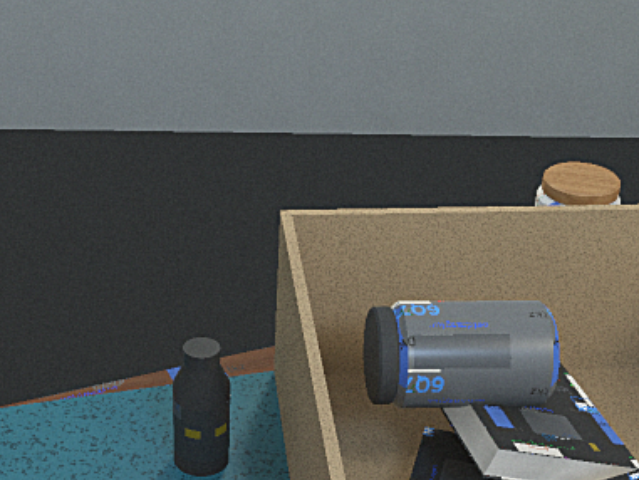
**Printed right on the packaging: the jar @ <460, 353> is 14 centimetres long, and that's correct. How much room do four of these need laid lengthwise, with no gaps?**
That comes to 56 centimetres.

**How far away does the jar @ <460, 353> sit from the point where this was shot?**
That's 93 centimetres.

